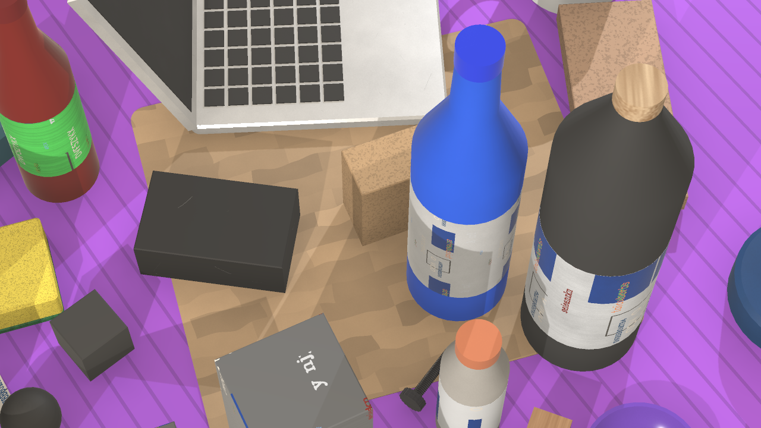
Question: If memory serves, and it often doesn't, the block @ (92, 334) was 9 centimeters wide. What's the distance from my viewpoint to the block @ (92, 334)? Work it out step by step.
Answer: True size ~ 4.5 cm
Opposite edges: (67, 353), (118, 315)
Size in pixels = sqrt((118 - 67)**2 + (353 - 315)**2) = 64 px
Focal length ~ 1570 px
Distance from the camera = focal length * true size / size in pixels = 1570 * 4.5 / 64 = 110.4 cm
